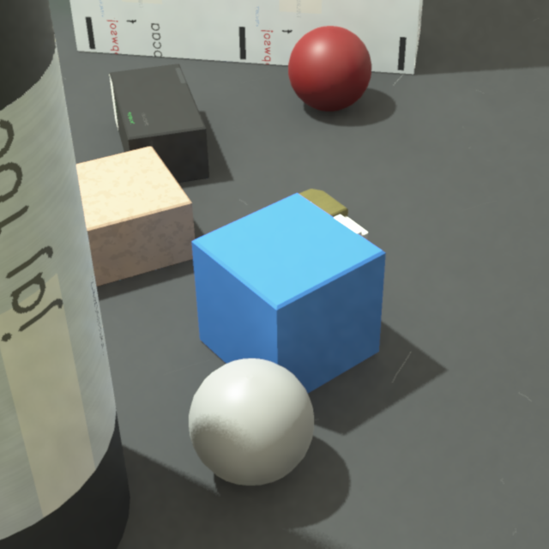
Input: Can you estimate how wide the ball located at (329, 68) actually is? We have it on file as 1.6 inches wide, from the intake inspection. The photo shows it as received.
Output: 1.6 inches
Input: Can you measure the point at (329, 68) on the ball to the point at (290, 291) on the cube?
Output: Approx. 7.5 inches
